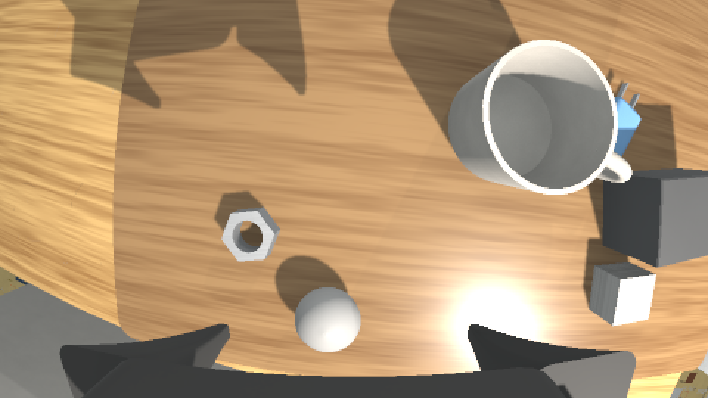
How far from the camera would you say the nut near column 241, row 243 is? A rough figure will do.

25 centimeters

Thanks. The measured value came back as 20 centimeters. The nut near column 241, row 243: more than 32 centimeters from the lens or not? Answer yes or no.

no

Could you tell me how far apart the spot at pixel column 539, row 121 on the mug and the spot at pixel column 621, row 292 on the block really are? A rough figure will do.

11 centimeters

